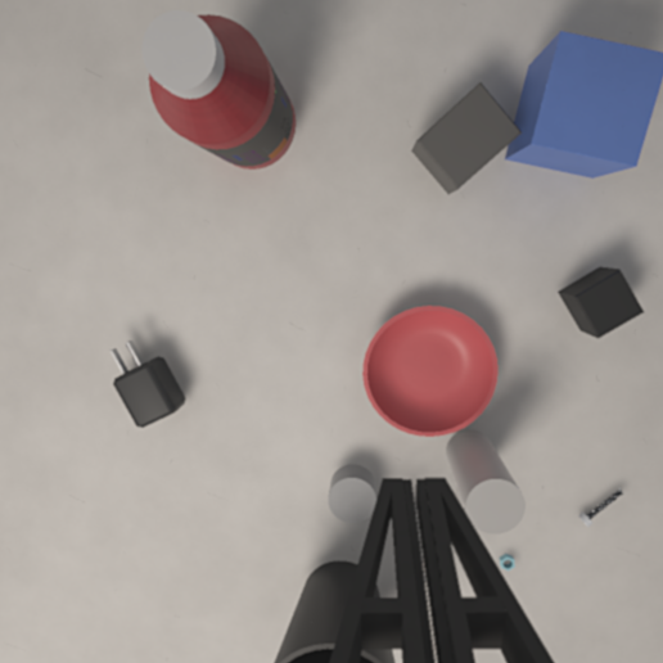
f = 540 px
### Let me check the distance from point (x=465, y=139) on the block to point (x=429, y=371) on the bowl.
15 centimetres

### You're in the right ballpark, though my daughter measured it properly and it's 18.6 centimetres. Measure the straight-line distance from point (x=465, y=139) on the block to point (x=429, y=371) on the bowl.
18.6 centimetres

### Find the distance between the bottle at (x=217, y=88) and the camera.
28.8 centimetres

